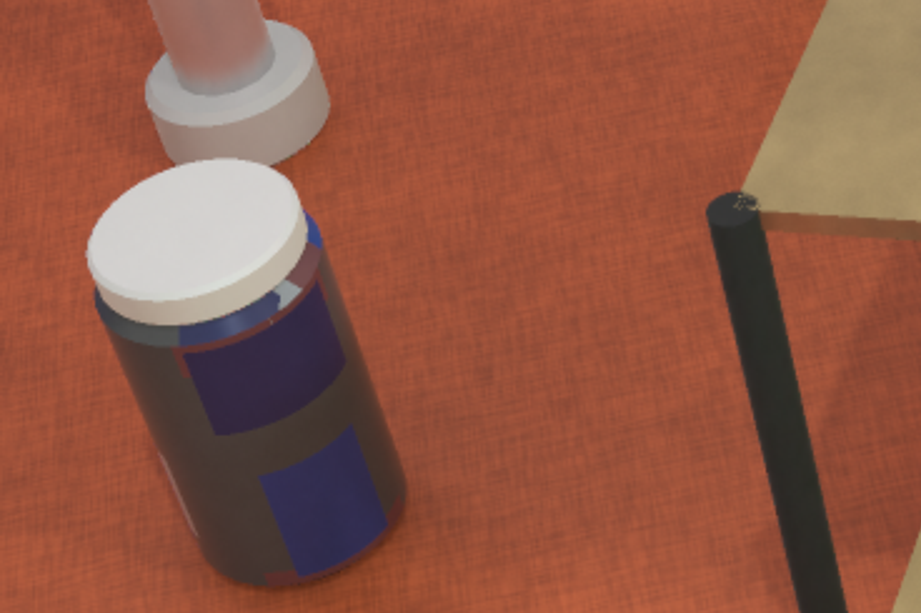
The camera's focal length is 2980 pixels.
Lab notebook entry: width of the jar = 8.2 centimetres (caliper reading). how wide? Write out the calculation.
True span = 8.2 cm (your figure)
No estimate is needed, so the answer is 8.2 cm.
